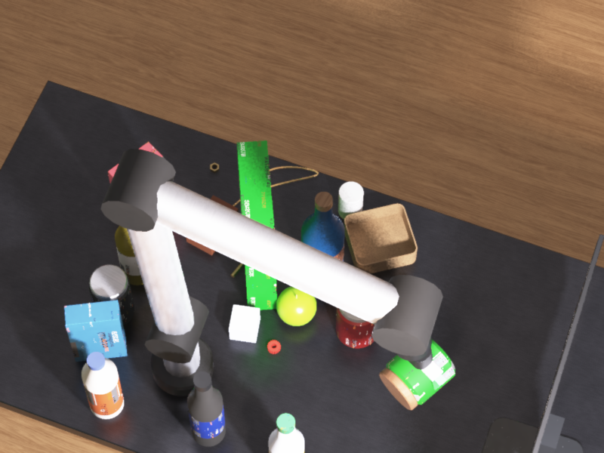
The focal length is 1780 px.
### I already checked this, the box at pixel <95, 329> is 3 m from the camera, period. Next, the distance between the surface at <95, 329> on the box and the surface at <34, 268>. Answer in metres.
roughly 0.25 metres

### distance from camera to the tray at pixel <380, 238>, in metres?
roughly 3.22 metres

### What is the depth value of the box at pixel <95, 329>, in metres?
3 metres

